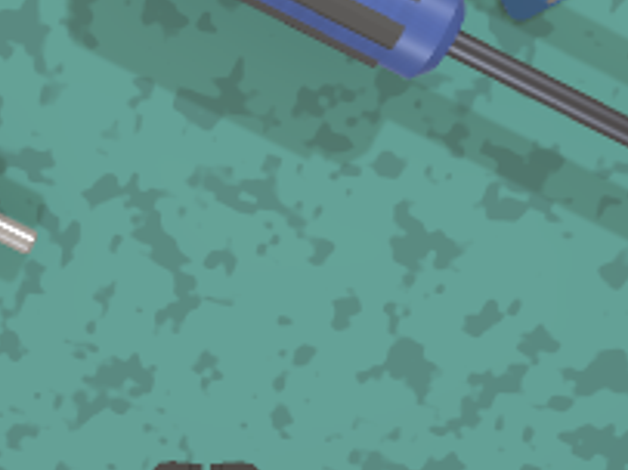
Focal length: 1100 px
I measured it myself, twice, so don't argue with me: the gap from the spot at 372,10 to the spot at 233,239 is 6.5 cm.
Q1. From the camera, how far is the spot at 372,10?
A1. Roughly 22 cm

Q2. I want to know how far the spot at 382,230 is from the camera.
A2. Roughly 25.8 cm

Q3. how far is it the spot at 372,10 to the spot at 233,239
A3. 6.5 cm

